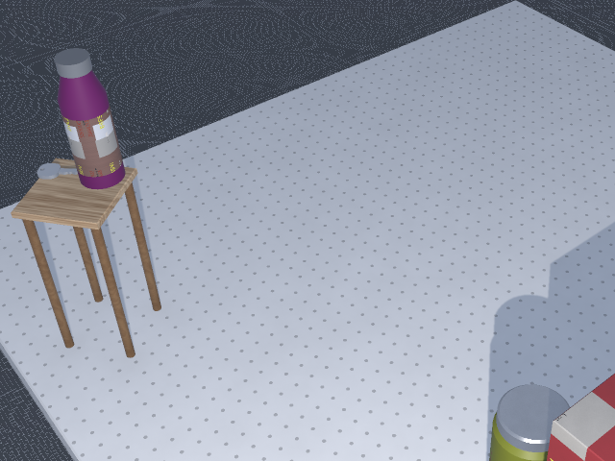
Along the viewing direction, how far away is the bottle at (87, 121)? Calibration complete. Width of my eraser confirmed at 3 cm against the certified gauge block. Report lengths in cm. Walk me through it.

Physical size ~ 4.2 cm
Endpoints: (64, 124), (111, 112)
Size in the image = sqrt((111 - 64)**2 + (124 - 112)**2) = 49 px
Focal length ~ 950 px
Distance from the camera = focal length * physical size / size in the image = 950 * 4.2 / 49 = 81.4 cm
